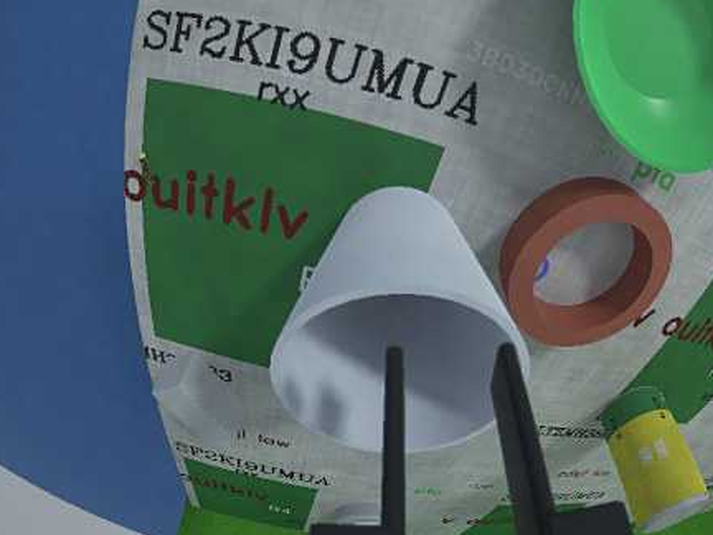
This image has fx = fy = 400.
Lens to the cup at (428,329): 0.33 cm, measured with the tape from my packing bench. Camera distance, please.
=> That 0.33 cm doesn't fit this picture. I'd estimate 19.7 cm.
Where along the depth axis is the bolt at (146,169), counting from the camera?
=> 19.7 cm
